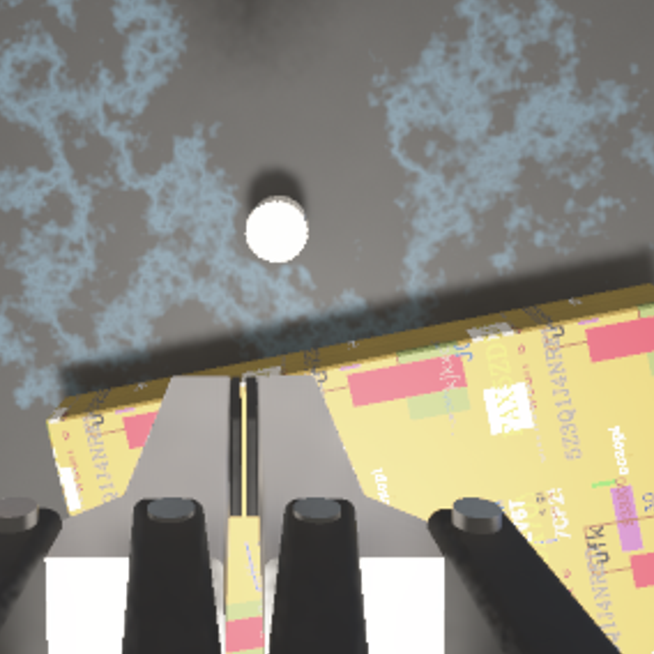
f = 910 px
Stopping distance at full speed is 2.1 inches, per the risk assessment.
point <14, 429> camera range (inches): 11.2
